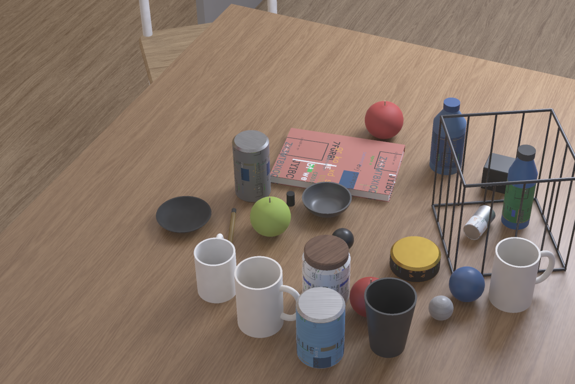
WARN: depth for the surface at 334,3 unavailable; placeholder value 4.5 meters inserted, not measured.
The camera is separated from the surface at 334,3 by 4.07 meters.
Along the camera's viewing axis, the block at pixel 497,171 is 1.86 meters out.
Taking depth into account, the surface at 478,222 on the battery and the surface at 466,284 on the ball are 0.17 meters apart.
